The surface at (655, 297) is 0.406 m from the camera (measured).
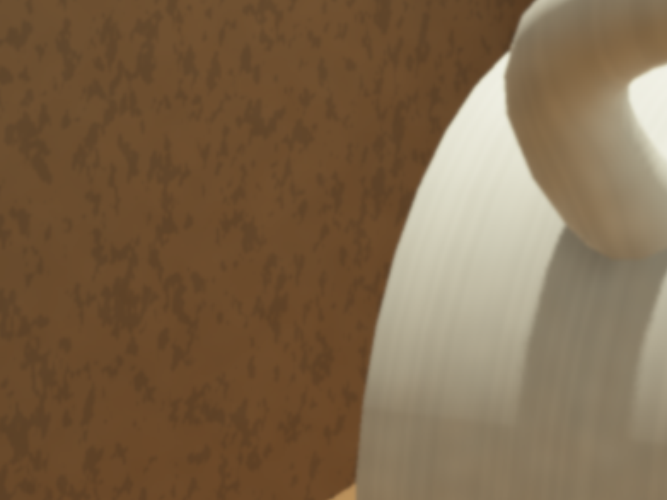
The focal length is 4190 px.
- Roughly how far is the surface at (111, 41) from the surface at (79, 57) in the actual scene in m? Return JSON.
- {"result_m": 0.008}
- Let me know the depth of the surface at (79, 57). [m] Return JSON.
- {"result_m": 0.507}
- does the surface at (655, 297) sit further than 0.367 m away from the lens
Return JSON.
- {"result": true}
